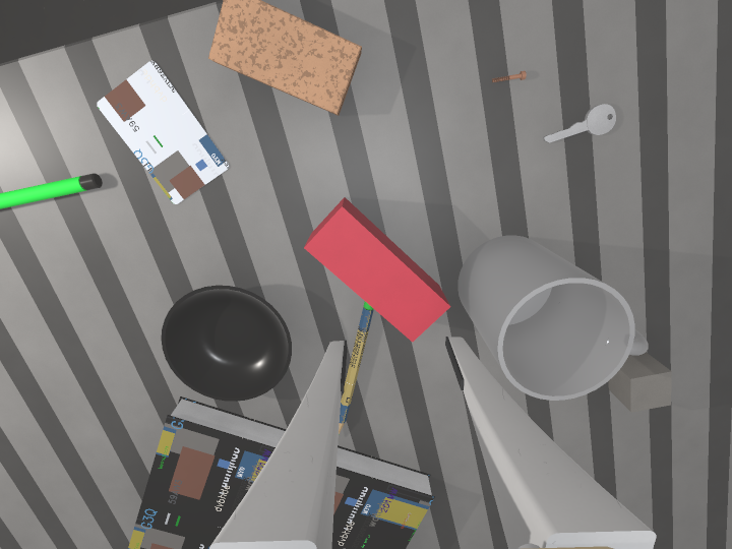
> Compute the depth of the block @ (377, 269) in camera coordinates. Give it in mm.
289 mm.
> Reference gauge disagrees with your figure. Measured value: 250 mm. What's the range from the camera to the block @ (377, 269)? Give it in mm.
250 mm.
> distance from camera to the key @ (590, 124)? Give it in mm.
260 mm.
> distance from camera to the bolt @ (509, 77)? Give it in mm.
251 mm.
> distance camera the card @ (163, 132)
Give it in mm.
261 mm.
